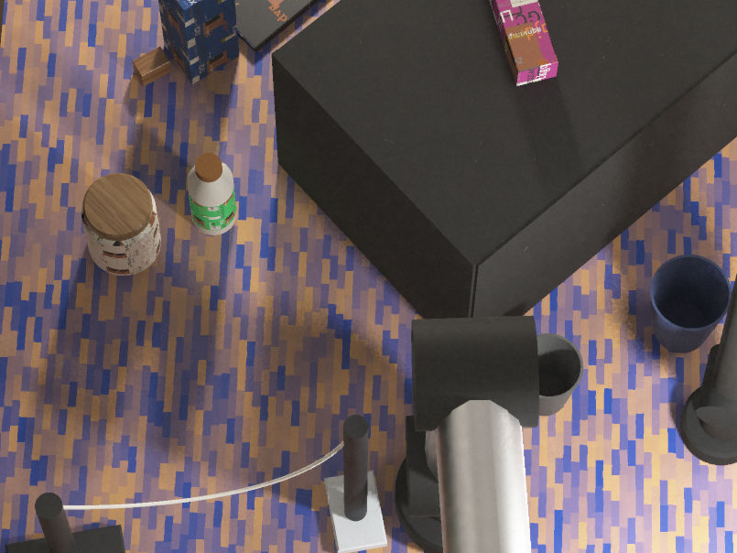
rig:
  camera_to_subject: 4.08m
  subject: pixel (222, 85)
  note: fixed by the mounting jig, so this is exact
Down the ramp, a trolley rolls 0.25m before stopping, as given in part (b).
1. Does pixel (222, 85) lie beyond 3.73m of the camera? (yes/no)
yes
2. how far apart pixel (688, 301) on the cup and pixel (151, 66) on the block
0.78m
